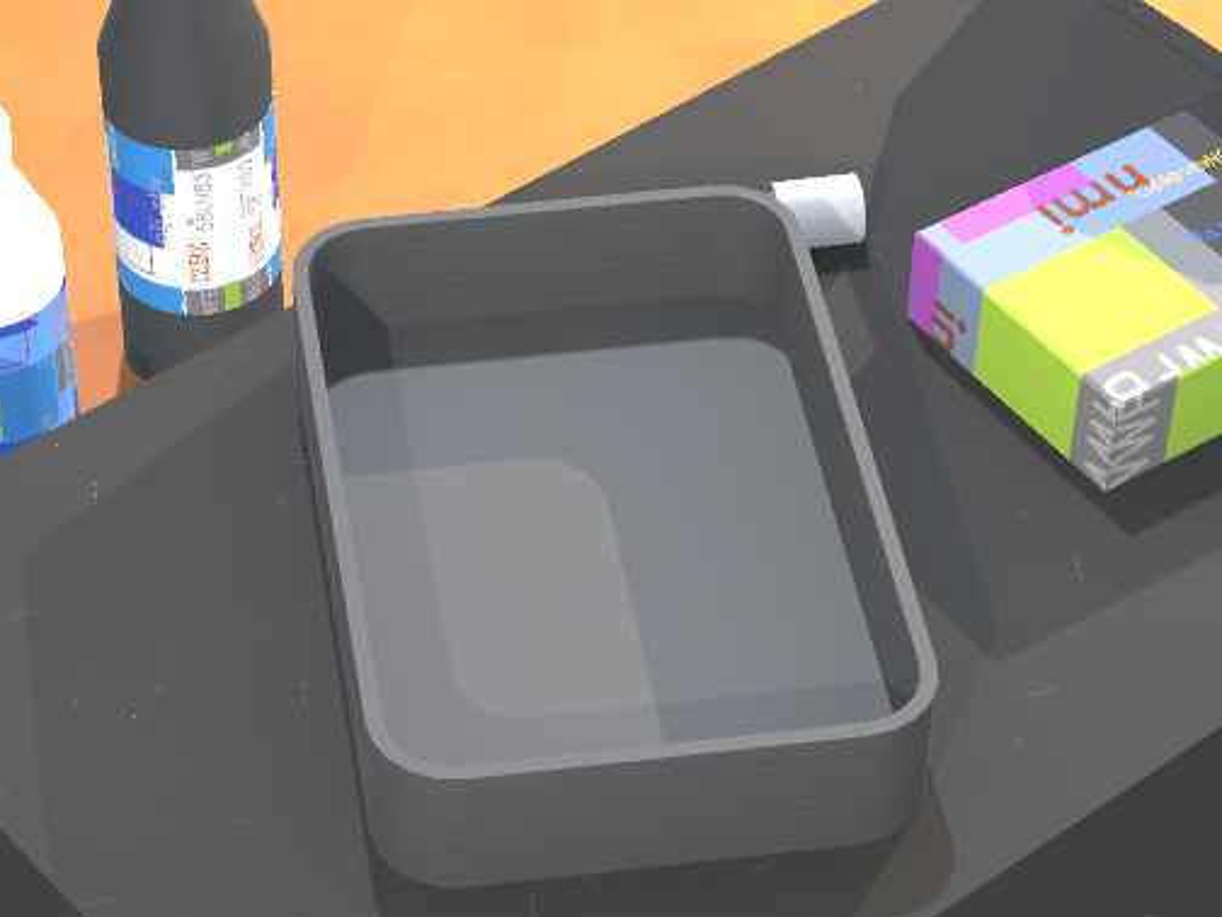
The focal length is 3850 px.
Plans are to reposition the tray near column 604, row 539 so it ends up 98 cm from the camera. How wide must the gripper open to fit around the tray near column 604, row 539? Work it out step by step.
Depth ~ 90.7 cm
Endpoints: (328, 576), (881, 487)
Apparent size = sqrt((881 - 328)**2 + (576 - 487)**2) = 560 px
Physical size = depth * apparent size / focal length = 90.7 * 560 / 3850 = 13.2 cm
